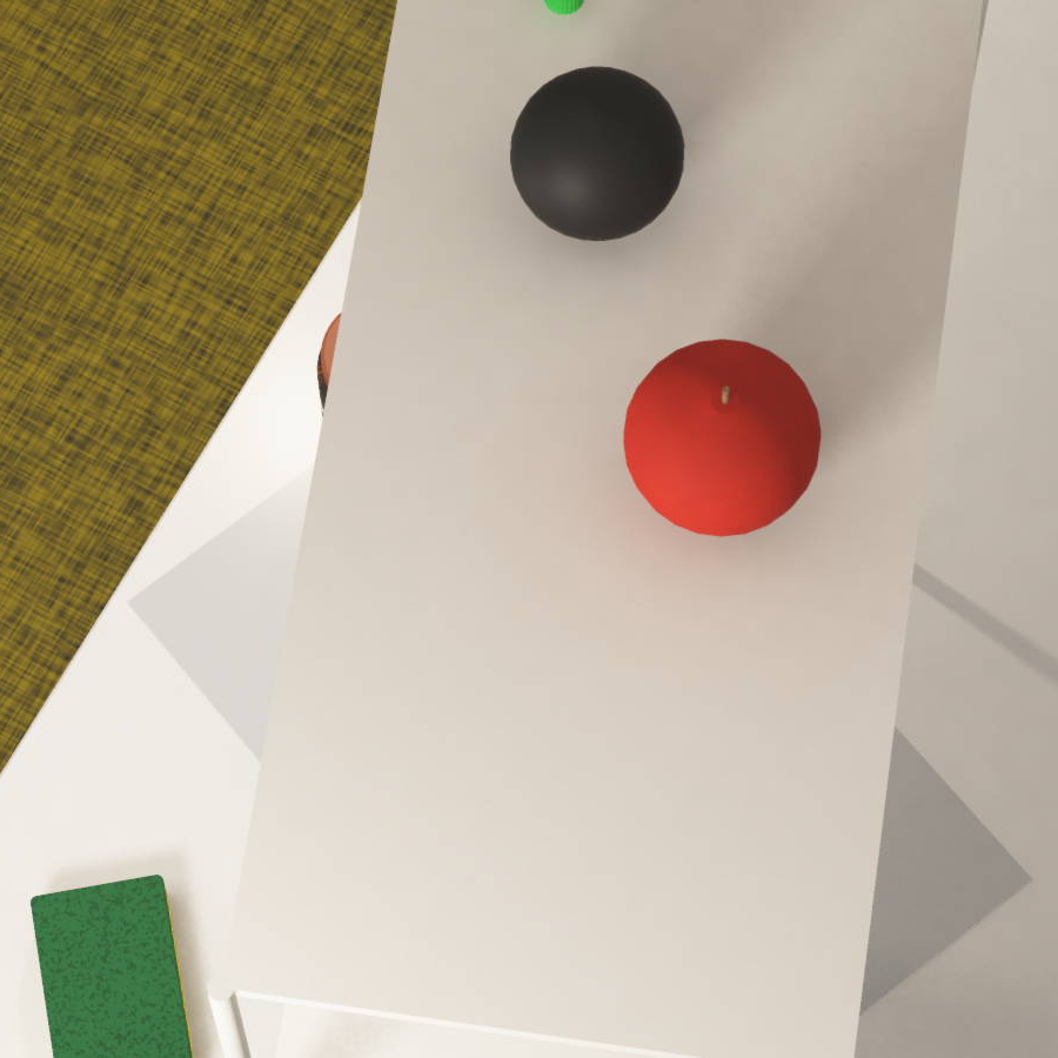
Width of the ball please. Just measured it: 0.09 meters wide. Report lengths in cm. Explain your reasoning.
Physical size ≈ 9.0 cm (your figure)
No estimate is needed, so the answer is 9.0 cm.
